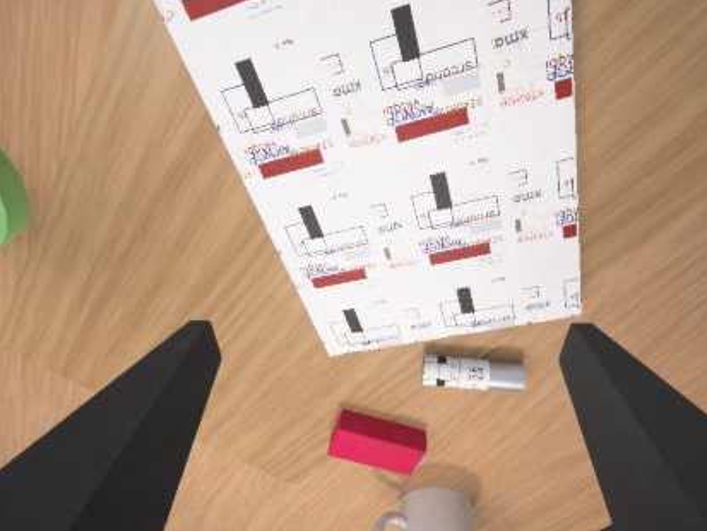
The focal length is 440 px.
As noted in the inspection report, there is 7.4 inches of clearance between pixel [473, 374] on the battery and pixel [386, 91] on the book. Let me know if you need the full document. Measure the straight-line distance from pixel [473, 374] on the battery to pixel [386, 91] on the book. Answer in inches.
7.4 inches

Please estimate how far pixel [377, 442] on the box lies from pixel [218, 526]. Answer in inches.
It comes to 11.4 inches.

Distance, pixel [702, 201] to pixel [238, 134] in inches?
Straight line: 9.7 inches.

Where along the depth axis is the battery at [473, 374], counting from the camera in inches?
11.5 inches from the camera.

